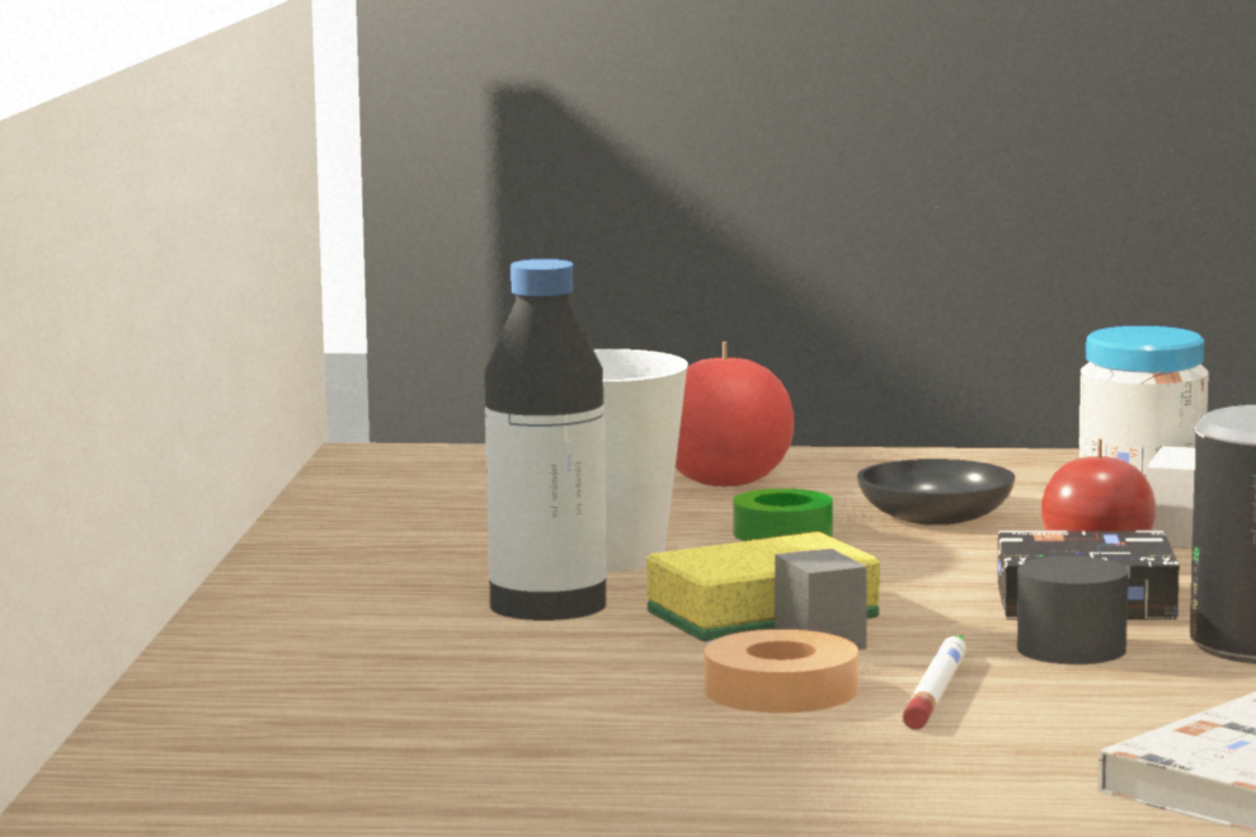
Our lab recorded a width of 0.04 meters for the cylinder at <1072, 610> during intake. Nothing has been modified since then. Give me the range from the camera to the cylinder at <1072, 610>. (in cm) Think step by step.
True size = 4.0 cm (given)
Endpoints: (1017, 610), (1127, 610)
Size in pixels = 1127 - 1017 = 110 px
Focal length ≈ 3250 px
Distance from the camera = focal length × true size / size in pixels = 3250 × 4.0 / 110 = 118.2 cm
